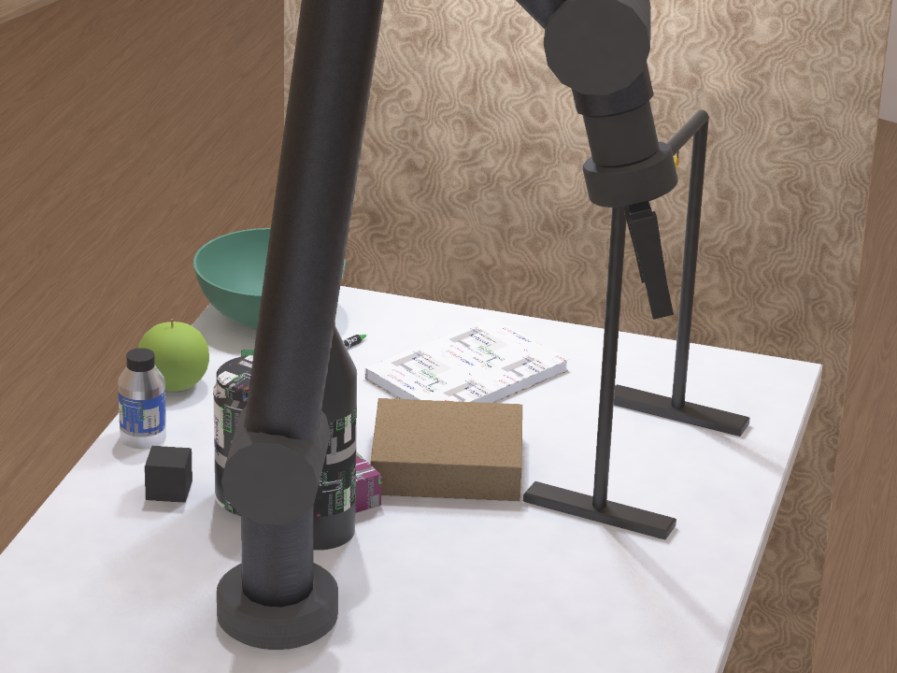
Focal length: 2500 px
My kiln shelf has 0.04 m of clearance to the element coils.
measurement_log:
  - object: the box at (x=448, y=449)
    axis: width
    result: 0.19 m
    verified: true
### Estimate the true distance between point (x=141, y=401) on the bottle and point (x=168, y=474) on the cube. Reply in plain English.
Straight-line distance, point (x=141, y=401) on the bottle to point (x=168, y=474) on the cube: 0.14 m.

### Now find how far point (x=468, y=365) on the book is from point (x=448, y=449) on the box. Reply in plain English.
The direct distance between point (x=448, y=449) on the box and point (x=468, y=365) on the book works out to 0.28 m.

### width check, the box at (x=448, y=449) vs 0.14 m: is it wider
yes

